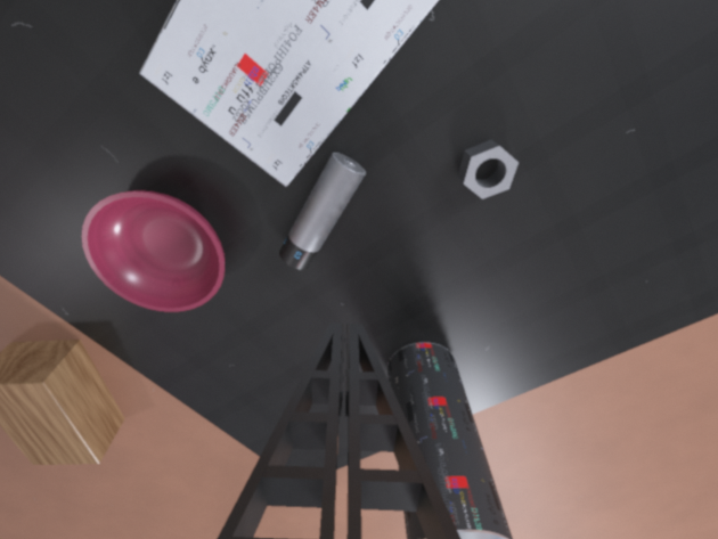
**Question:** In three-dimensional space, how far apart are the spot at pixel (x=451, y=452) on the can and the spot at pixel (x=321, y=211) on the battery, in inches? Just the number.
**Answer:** 6

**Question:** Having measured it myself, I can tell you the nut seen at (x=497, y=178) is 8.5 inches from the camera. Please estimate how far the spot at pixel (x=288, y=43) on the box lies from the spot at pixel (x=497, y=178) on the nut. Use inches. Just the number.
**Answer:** 5.1

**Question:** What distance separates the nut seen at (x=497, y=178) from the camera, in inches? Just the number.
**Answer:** 8.5

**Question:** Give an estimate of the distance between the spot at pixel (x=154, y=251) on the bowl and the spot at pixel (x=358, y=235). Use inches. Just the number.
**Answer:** 5.2

